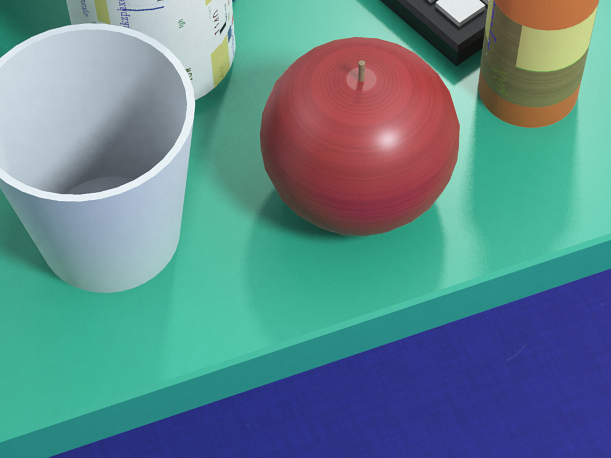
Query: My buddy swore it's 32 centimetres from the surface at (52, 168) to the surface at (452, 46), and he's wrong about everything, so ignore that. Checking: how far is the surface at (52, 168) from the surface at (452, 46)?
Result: 18.8 centimetres.
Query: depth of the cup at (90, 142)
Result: 65.2 centimetres.
